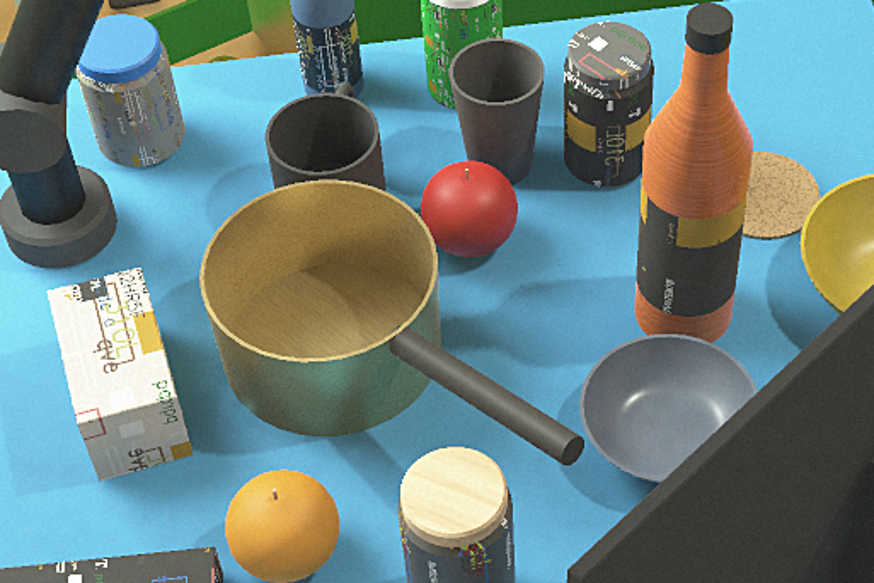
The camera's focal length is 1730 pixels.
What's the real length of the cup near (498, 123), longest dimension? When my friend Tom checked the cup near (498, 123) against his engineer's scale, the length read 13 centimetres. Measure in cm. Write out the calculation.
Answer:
Real span ~ 13.0 cm (your figure)
No estimate is needed, so the answer is 13.0 cm.
